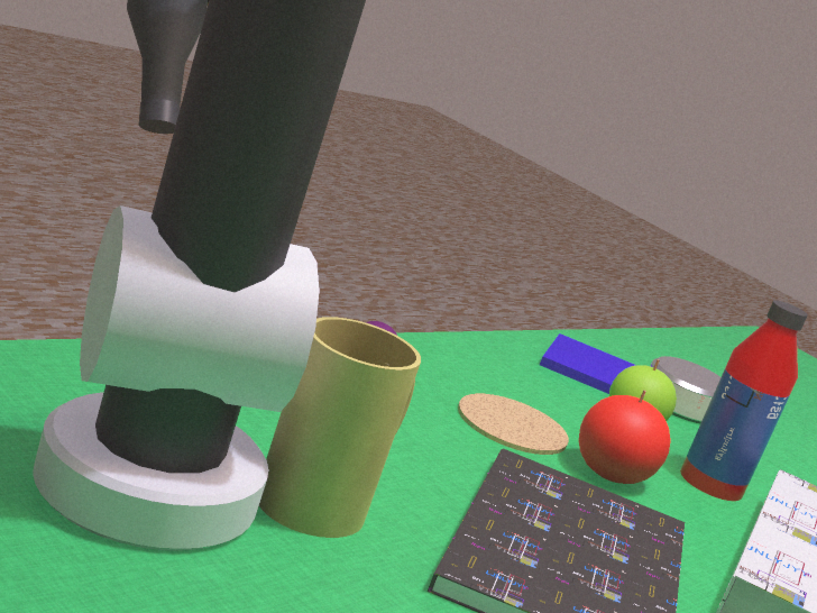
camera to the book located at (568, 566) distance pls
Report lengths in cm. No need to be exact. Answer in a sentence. It's about 77 cm away.
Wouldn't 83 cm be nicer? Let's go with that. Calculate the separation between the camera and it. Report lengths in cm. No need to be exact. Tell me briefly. About 77 cm.
